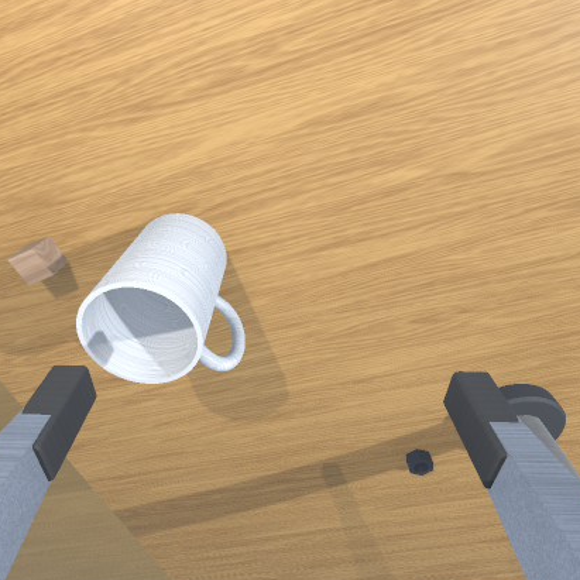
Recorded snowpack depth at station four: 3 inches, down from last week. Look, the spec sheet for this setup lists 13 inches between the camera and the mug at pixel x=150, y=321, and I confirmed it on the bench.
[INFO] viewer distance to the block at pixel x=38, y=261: 13.1 inches.
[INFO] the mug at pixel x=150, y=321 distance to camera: 13 inches.
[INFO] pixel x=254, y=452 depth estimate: 20.2 inches.
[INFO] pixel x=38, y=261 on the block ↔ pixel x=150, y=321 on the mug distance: 4.6 inches.
